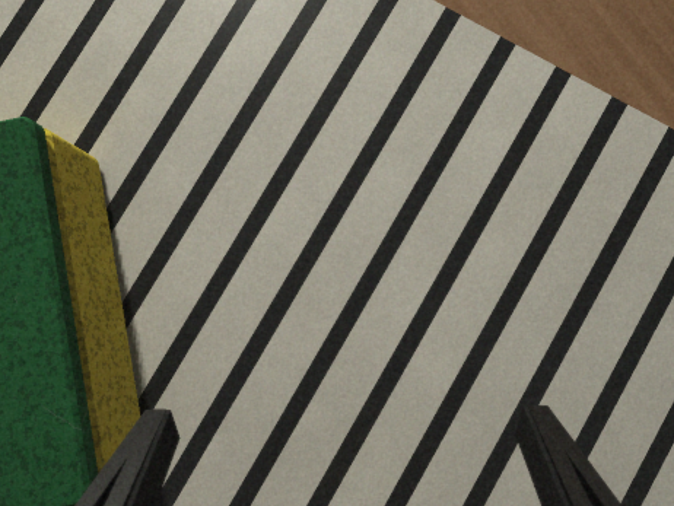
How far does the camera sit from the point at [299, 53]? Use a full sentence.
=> In camera coordinates, the point at [299, 53] has a depth of 6.4 inches.
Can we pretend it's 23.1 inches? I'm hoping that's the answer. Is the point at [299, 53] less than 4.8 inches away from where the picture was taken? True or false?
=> False.
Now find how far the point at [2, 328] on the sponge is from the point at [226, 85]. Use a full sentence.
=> The straight-line distance between the point at [2, 328] on the sponge and the point at [226, 85] is 3.9 inches.
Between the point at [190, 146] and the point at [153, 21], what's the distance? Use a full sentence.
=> The 3D distance between the point at [190, 146] and the point at [153, 21] comes to 1.8 inches.
